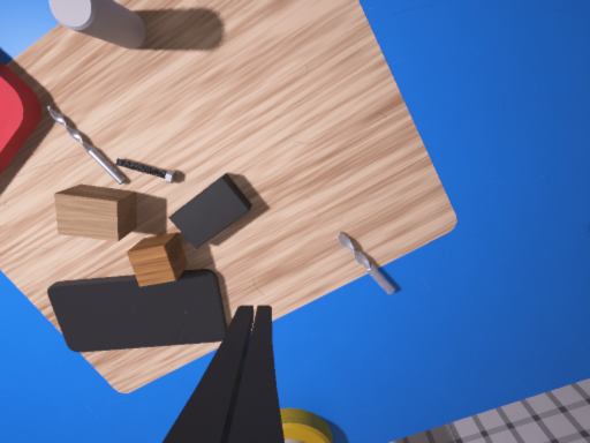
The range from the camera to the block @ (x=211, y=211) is 26 cm.
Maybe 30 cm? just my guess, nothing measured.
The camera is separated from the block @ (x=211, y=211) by 26 cm.
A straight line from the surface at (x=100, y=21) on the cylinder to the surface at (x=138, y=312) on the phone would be 22.6 cm long.
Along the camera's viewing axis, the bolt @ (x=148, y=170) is 26 cm out.
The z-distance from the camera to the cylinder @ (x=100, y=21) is 18.4 cm.
